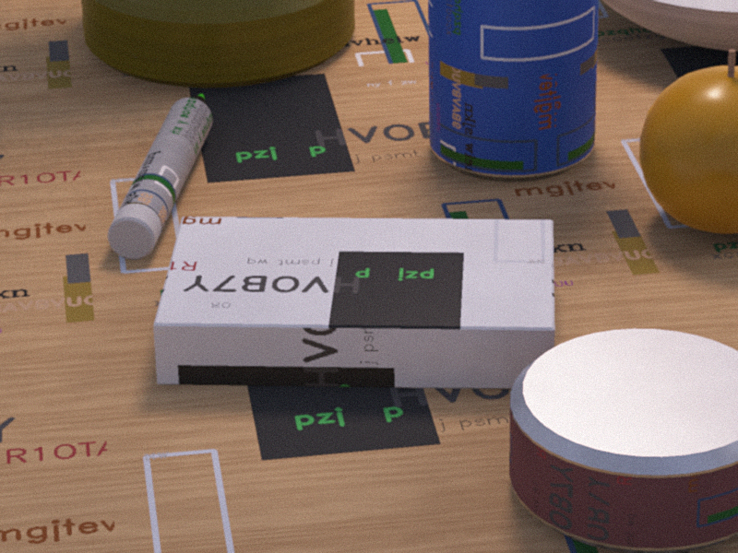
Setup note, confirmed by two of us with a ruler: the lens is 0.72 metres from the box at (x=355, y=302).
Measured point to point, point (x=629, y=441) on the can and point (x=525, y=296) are 0.09 metres apart.
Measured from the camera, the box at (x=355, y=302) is 0.72 metres away.
